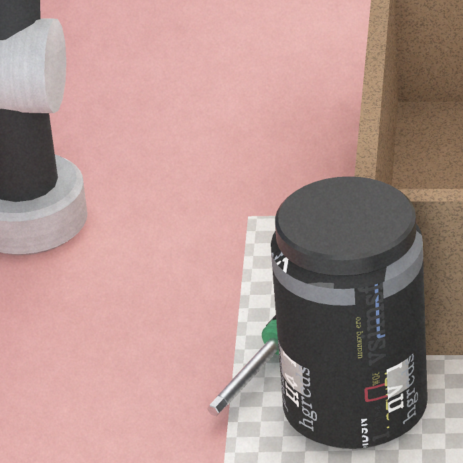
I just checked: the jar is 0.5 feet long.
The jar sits 4.4 feet from the camera.
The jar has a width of 0.3 feet.
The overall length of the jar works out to 0.5 feet.
